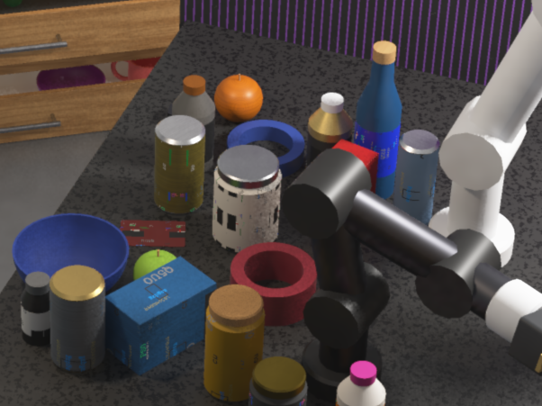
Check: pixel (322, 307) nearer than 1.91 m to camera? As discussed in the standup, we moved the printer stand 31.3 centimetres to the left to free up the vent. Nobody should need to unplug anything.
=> Nope.
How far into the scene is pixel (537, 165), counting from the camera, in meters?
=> Approx. 3.05 m.
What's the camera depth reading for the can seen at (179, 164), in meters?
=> Approx. 2.87 m.
